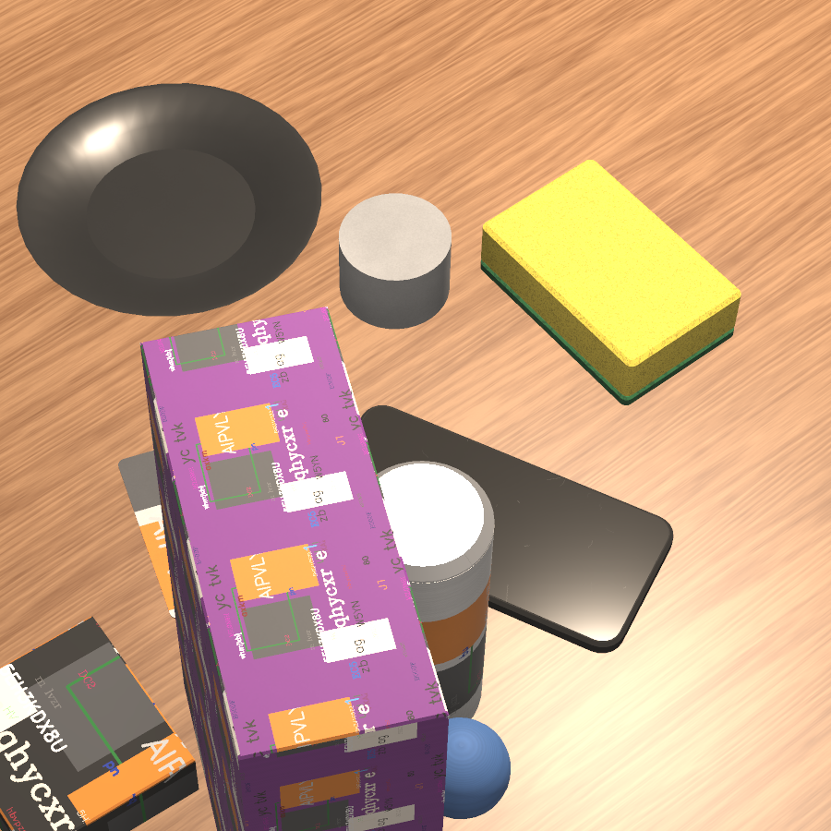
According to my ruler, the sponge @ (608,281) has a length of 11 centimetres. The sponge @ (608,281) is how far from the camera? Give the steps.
Real size = 11.0 cm, as given
Endpoints: (526, 199), (695, 361)
Size in pixels = sqrt((695 - 526)**2 + (361 - 199)**2) = 234 px
Focal length ~ 2420 px
Depth = focal length * real size / size in pixels = 2420 * 11.0 / 234 = 113.8 cm
